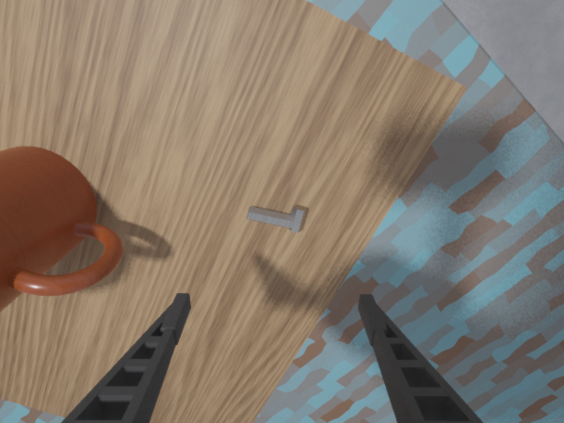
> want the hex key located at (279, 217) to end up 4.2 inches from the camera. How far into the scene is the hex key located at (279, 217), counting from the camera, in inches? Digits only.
9
